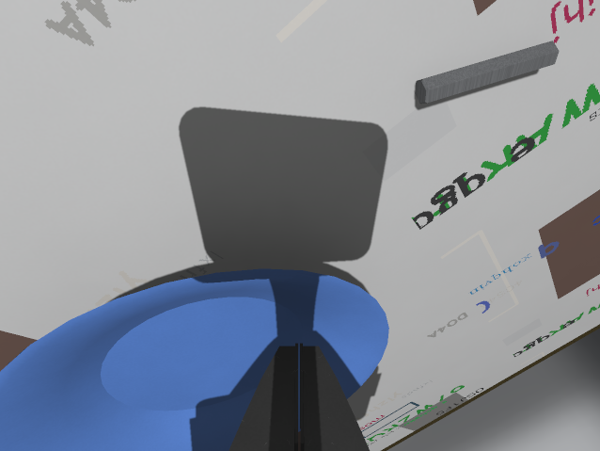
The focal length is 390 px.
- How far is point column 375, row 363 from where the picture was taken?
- 6.7 in
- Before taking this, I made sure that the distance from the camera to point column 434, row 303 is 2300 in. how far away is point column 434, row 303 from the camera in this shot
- It looks closer to 7.7 in, so I'd double-check that 2300 in.
